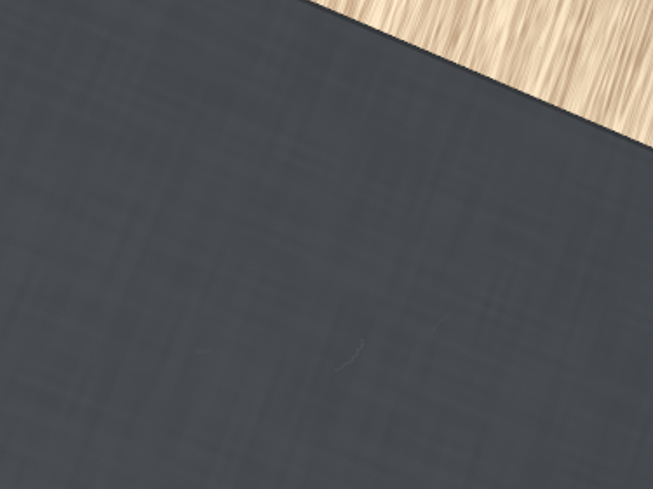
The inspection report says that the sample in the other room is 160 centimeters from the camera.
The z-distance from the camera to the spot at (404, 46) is 21.8 centimeters.
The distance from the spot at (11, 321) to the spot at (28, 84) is 4.5 centimeters.
